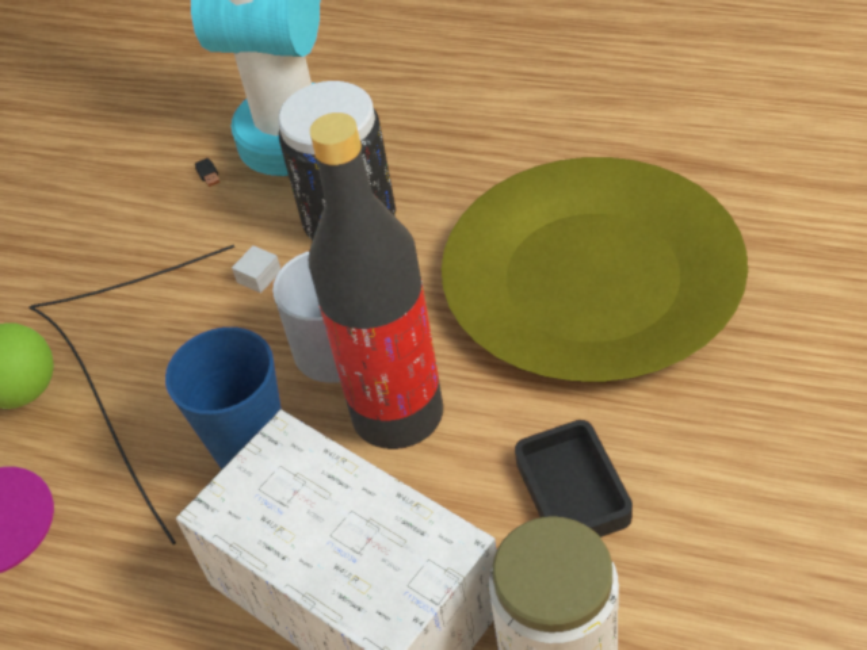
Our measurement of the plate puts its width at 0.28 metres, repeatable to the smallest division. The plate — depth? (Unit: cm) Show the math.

True span = 28.0 cm (as stated)
Edge pixels: (442, 269), (747, 269)
Span in the image = 747 - 442 = 305 px
Focal length ~ 1220 px
Distance = focal length * true span / span in the image = 1220 * 28.0 / 305 = 112.0 cm
